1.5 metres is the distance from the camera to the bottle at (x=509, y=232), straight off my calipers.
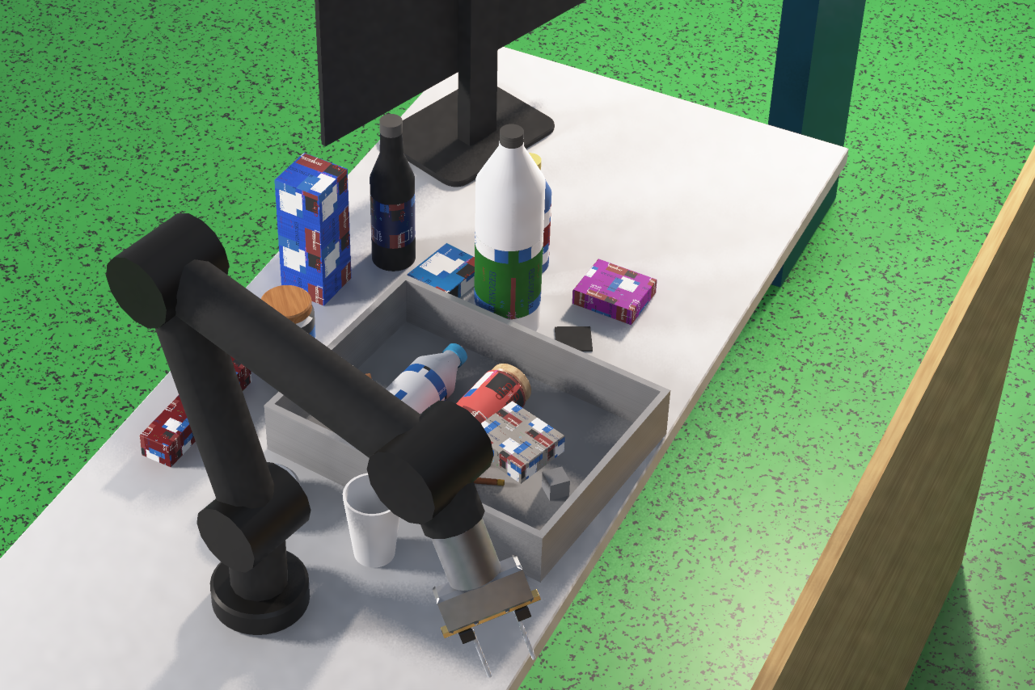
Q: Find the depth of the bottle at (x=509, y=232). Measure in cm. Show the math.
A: Depth ≈ 150.0 cm, as given
There's nothing to calculate: the depth is 150.0 cm.
